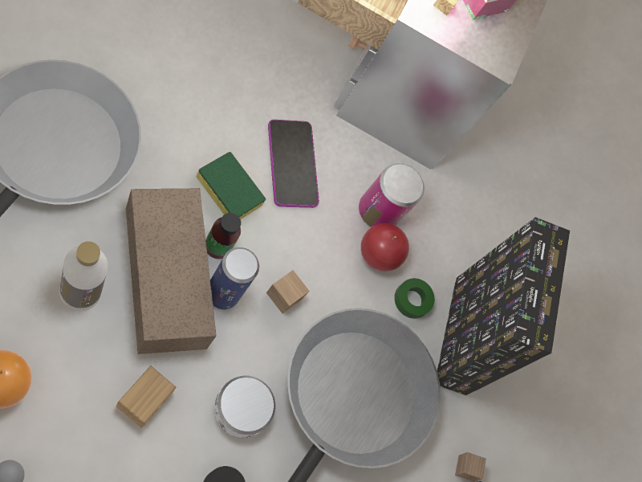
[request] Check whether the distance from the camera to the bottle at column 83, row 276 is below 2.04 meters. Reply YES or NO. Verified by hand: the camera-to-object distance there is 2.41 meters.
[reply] NO
